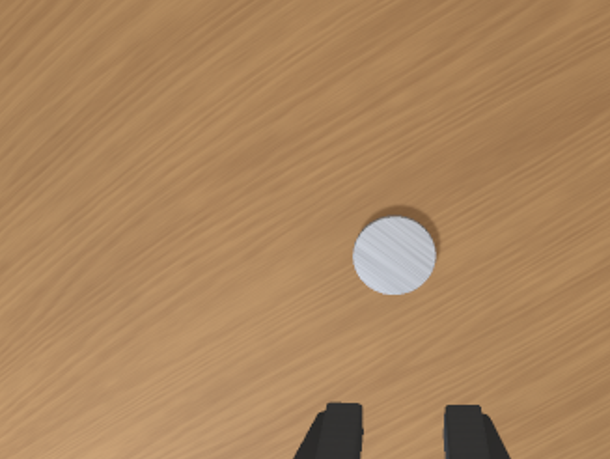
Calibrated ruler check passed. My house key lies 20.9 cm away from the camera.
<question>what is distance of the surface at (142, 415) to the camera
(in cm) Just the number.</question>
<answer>21.5</answer>
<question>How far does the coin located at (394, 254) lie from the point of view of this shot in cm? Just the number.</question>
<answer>18.3</answer>
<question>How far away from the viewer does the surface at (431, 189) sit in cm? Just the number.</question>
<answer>17.8</answer>
